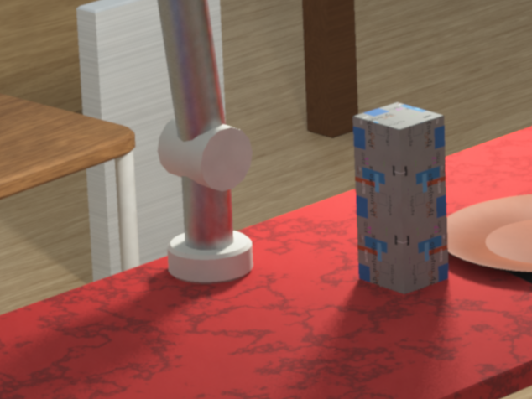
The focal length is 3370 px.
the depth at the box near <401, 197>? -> I'd say 372 centimeters.
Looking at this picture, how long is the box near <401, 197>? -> My estimate is 21 centimeters.
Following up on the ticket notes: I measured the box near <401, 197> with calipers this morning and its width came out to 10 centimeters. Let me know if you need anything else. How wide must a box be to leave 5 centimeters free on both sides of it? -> It works out to 20 centimeters.
